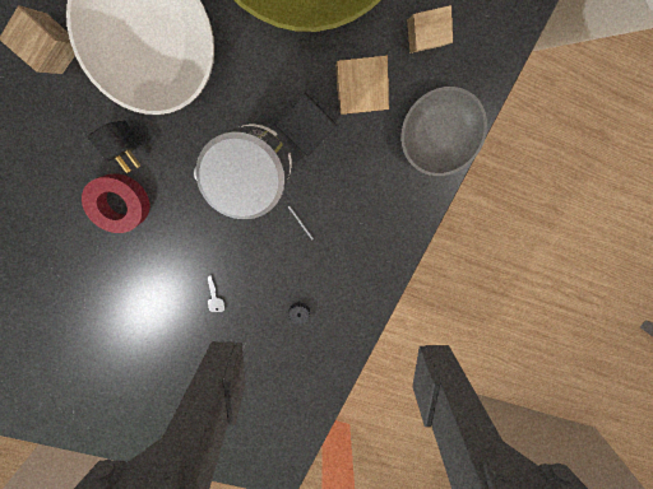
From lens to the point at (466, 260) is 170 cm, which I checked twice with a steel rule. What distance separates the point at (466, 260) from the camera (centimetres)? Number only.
170
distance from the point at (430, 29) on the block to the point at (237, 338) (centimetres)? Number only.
56
